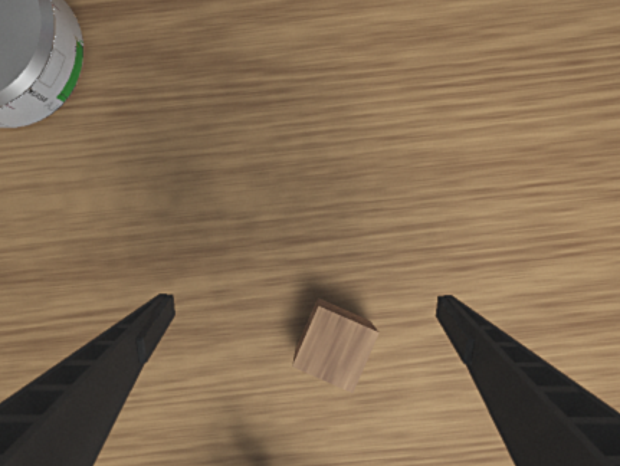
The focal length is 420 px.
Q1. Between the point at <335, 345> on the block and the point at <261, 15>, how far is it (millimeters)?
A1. Somewhere around 186 mm.

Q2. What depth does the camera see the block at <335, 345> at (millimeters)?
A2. Depth: 201 mm.

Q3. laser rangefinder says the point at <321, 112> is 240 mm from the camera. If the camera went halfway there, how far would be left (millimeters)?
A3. It works out to 120 mm.

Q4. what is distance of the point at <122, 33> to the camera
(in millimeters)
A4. Depth: 242 mm.

